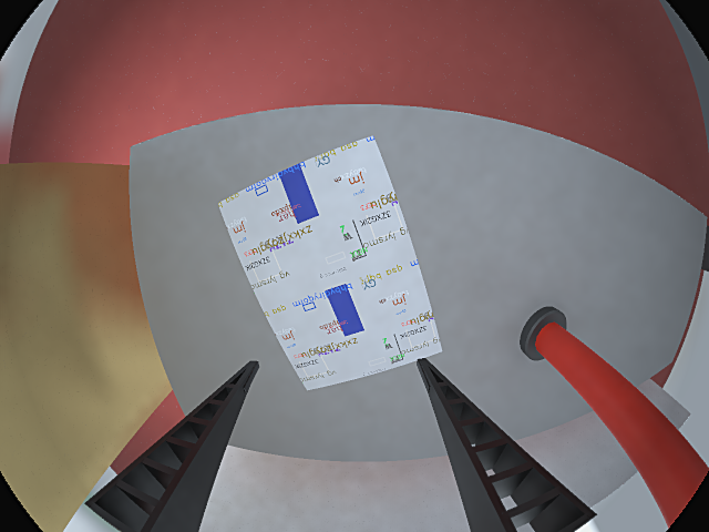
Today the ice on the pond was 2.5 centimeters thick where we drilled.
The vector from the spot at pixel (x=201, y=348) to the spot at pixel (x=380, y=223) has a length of 33.5 centimeters.
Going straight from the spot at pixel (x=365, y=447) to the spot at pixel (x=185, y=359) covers 35.7 centimeters.
